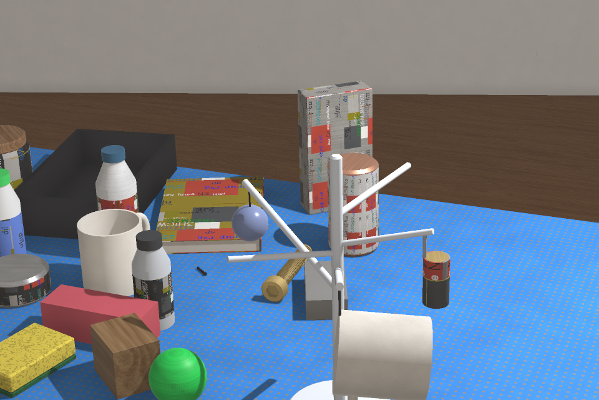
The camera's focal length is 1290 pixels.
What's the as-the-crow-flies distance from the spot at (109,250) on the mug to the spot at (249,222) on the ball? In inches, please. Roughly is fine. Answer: The straight-line distance between the spot at (109,250) on the mug and the spot at (249,222) on the ball is 11 in.
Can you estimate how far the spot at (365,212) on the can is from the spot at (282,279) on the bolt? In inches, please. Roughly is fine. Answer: A straight line from the spot at (282,279) on the bolt to the spot at (365,212) on the can would be 6 in long.
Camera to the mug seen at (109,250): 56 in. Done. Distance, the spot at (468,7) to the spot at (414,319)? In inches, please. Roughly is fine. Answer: The Euclidean distance from the spot at (468,7) to the spot at (414,319) measures 117 in.
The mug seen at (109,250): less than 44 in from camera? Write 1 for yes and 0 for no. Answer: 0
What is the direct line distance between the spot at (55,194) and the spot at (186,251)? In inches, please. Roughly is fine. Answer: From the spot at (55,194) to the spot at (186,251) it is 10 in.
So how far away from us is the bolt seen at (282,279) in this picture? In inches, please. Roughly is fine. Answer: The bolt seen at (282,279) has a depth from the camera of 56 in.
